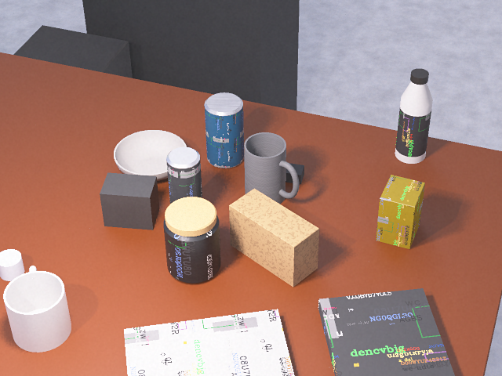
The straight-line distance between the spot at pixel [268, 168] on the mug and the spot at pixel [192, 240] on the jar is 0.2 m.
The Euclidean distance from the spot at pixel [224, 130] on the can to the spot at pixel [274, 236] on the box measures 0.3 m.
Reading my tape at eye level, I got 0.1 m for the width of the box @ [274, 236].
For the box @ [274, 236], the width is 0.1 m.
